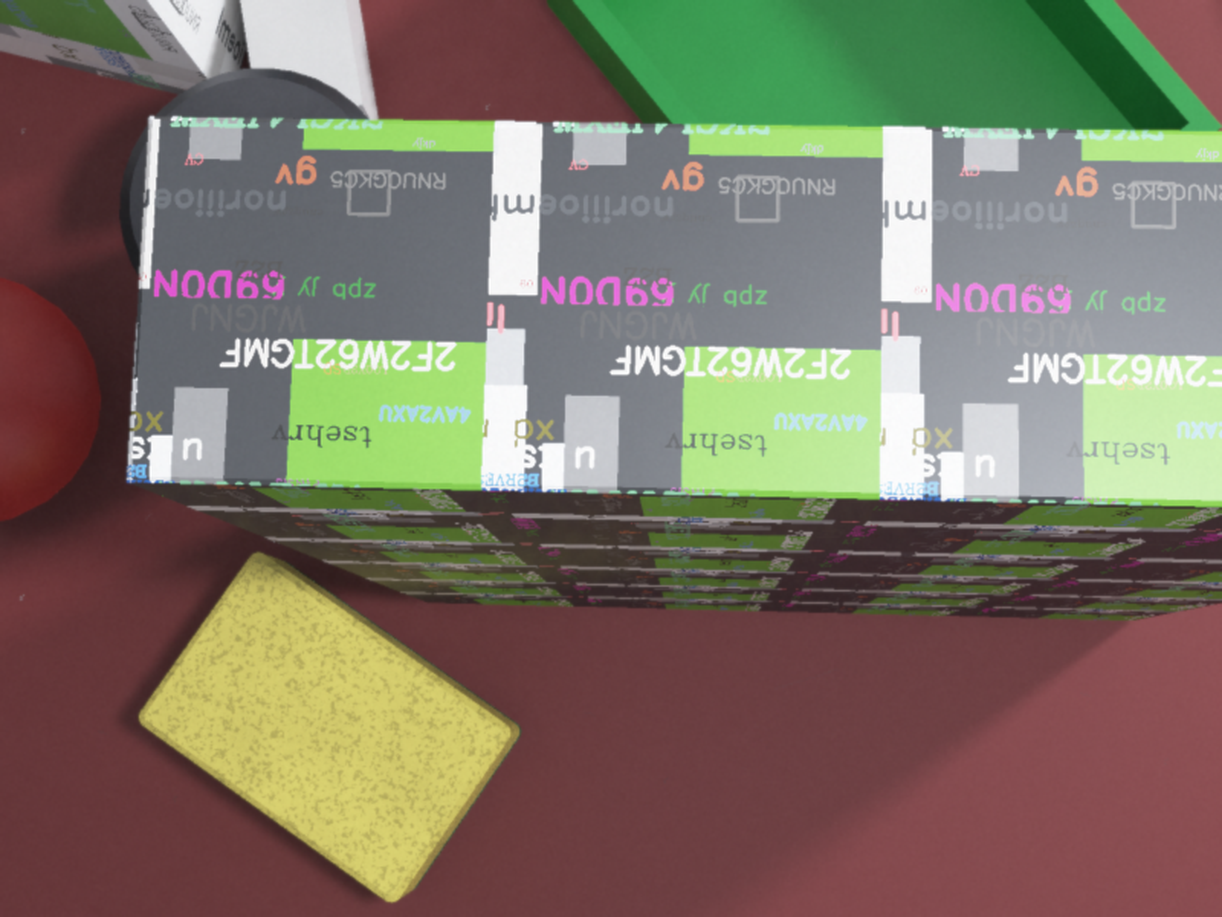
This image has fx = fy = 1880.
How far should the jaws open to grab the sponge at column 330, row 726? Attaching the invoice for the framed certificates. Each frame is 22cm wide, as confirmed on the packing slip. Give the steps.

Distance ≈ 54.7 cm
Opposite edges: (267, 815), (393, 636)
Size in pixels = sqrt((393 - 267)^2 + (815 - 636)^2) = 219 px
Real size = distance * size in pixels / focal length = 54.7 * 219 / 1880 = 6.4 cm
